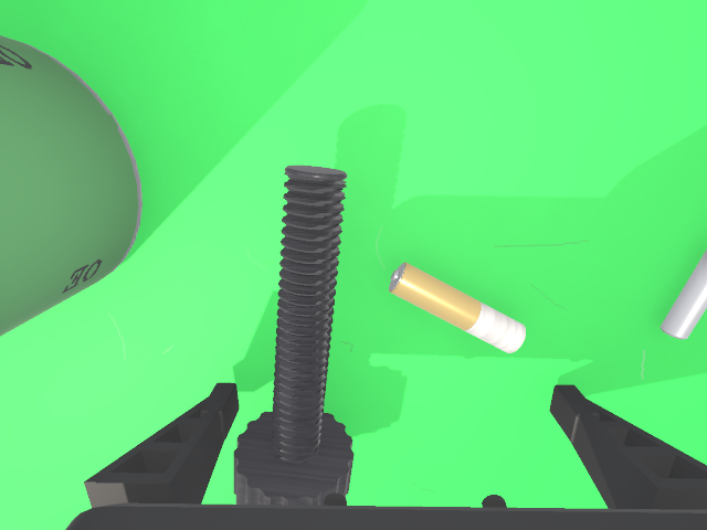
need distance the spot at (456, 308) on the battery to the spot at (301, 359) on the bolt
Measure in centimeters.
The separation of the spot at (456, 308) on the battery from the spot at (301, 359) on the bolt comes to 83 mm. 8.3 centimeters
